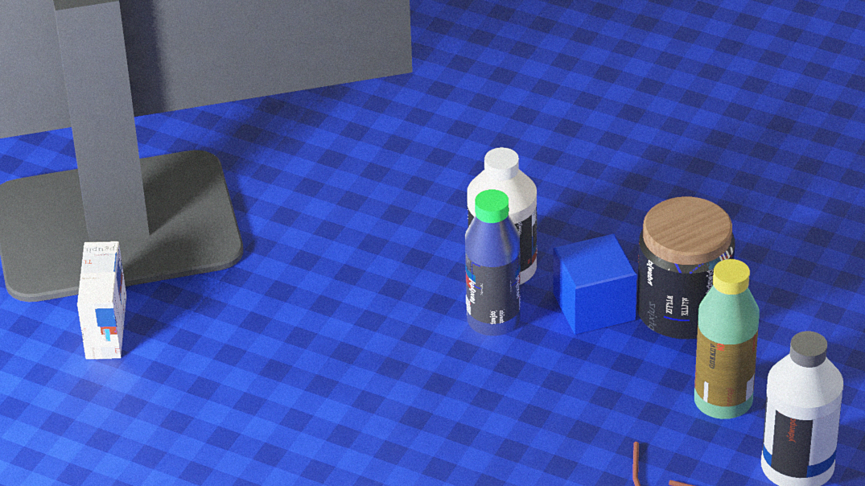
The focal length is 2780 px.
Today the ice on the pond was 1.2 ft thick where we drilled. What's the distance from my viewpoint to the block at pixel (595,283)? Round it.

8 ft

